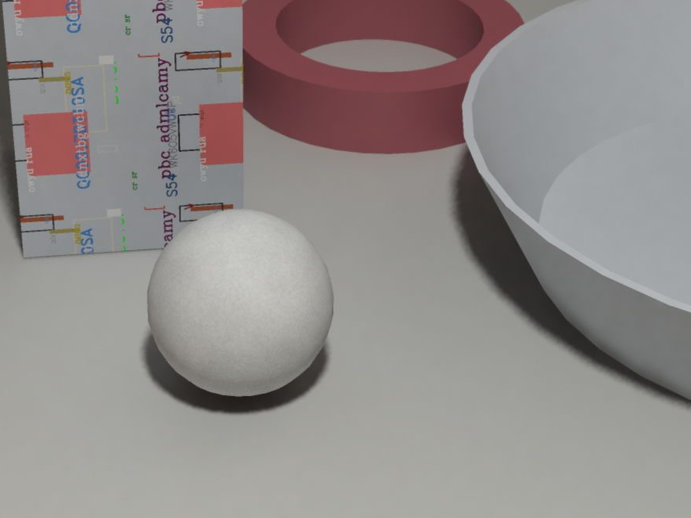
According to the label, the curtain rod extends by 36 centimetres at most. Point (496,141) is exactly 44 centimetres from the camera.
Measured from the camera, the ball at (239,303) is 36.6 centimetres away.
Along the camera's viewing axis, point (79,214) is 43 centimetres out.
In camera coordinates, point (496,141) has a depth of 44 centimetres.
